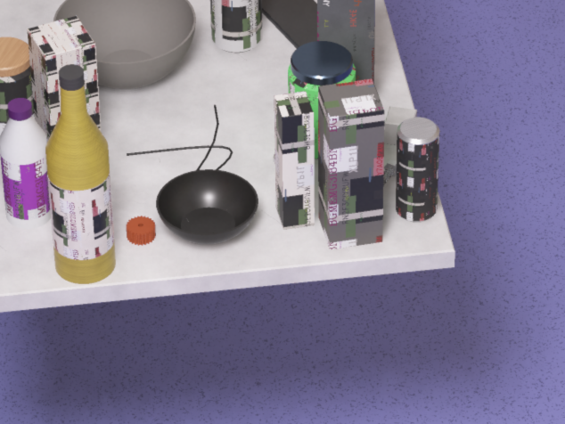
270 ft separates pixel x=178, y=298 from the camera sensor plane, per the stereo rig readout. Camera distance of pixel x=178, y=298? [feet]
That 270 ft doesn't fit this picture. I'd estimate 14.5 ft.
